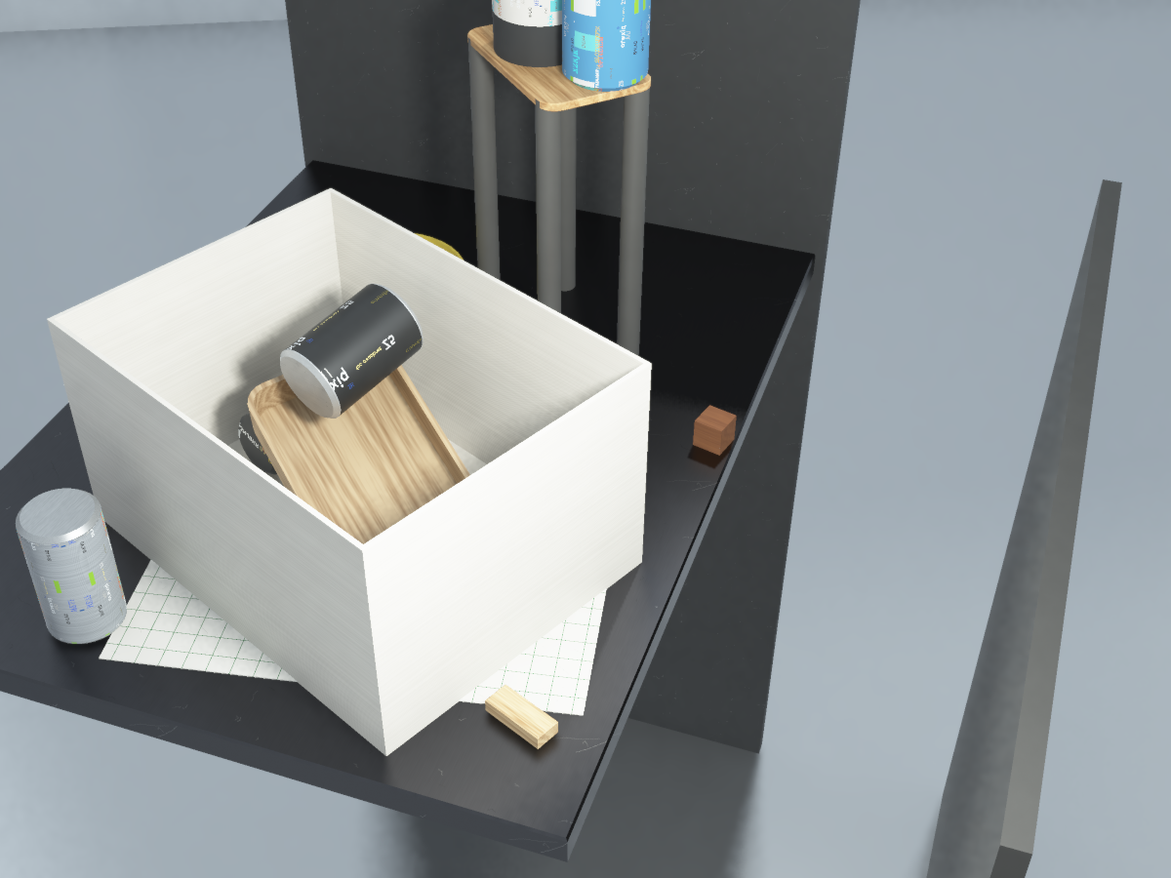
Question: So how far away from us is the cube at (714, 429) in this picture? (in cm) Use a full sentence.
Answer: In camera coordinates, the cube at (714, 429) has a depth of 143 centimeters.

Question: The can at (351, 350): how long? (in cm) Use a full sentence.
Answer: The true length of the can at (351, 350), not its pixel size, is 12 centimeters.

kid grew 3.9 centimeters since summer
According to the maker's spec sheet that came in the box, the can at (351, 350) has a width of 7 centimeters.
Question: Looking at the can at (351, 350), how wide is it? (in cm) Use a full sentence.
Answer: The span of the can at (351, 350) from edge to edge is 7 centimeters.

